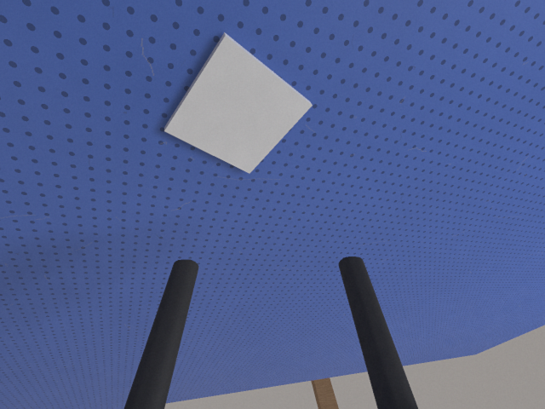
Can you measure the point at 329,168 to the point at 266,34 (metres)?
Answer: 0.095
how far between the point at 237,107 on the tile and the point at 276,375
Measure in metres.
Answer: 0.628
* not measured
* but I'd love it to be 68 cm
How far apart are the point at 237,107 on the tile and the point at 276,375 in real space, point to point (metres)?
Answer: 0.628
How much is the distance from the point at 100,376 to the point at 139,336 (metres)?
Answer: 0.143
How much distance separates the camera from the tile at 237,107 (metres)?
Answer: 0.146
